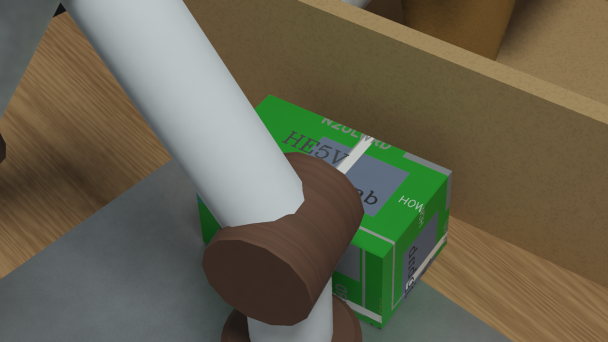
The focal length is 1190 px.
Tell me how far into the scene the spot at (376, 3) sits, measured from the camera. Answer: The spot at (376, 3) has a depth from the camera of 34.8 inches.
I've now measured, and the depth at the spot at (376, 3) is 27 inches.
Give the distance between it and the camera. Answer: The spot at (376, 3) is at a depth of 27 inches.
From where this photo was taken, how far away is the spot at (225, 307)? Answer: The range from the camera to the spot at (225, 307) is 21.1 inches.
